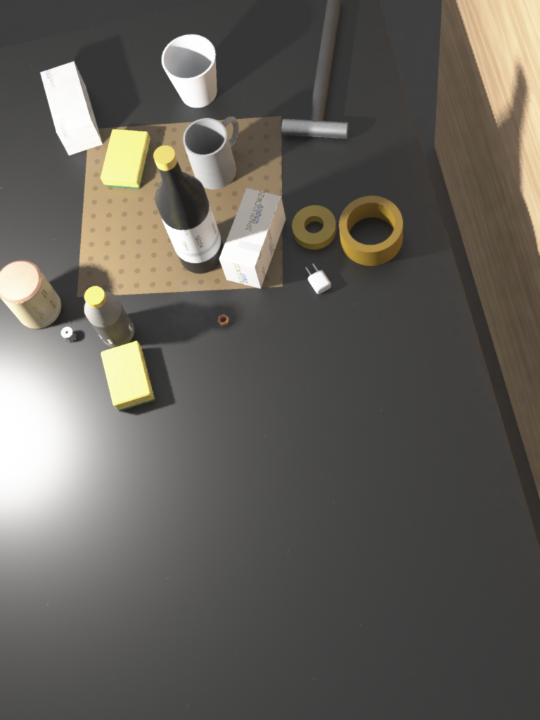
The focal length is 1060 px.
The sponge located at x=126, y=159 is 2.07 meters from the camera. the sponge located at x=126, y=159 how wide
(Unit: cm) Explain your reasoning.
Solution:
Depth: about 207.0 cm (as stated)
Edge pixels: (106, 154), (145, 163)
Size in the image = sqrt((145 - 106)^2 + (163 - 154)^2) = 40 px
True size = depth * size in the image / focal length = 207.0 * 40 / 1060 = 7.8 cm
